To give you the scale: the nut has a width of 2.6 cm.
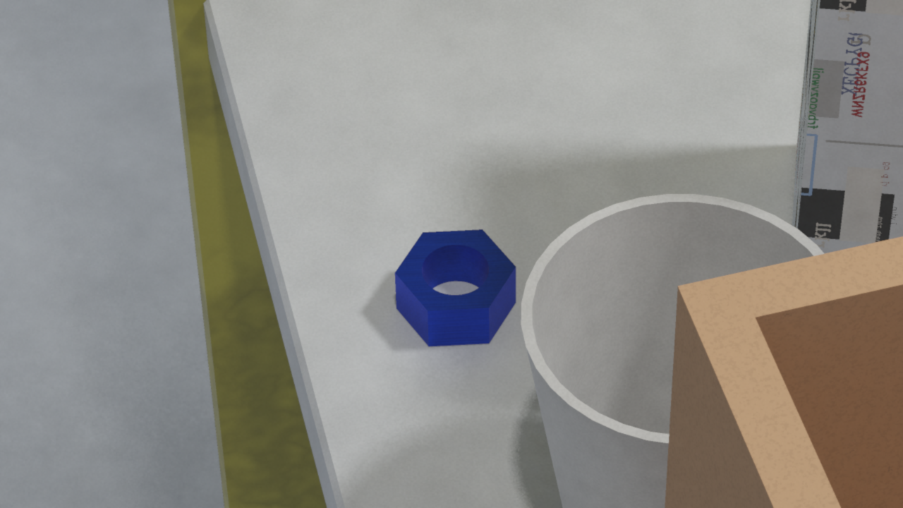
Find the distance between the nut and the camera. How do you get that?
True size ≈ 2.6 cm (your figure)
Edge pixels: (396, 290), (515, 285)
Apparent size = sqrt((515 - 396)^2 + (290 - 285)^2) = 119 px
Focal length ≈ 3170 px
Depth = focal length * true size / apparent size = 3170 * 2.6 / 119 = 69.3 cm
